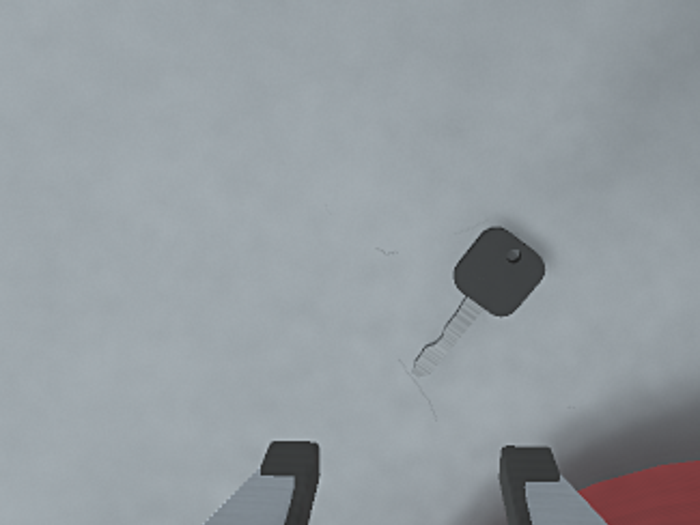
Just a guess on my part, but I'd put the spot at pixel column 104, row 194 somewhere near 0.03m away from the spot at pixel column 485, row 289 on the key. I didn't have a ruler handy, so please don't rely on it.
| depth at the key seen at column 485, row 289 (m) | 0.188 |
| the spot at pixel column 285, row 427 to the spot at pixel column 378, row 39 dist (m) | 0.115 |
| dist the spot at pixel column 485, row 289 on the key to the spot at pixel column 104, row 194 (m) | 0.109 |
